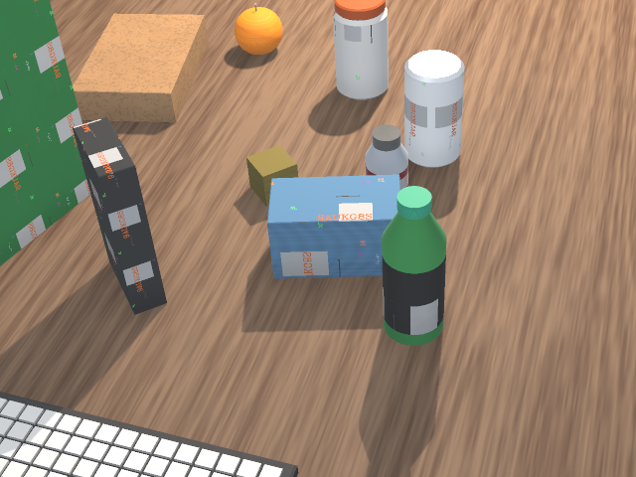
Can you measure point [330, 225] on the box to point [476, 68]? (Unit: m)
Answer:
0.439 m
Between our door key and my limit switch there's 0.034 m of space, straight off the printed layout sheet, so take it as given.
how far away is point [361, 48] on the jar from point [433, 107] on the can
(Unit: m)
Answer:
0.164 m
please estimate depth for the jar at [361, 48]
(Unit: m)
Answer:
1.183 m
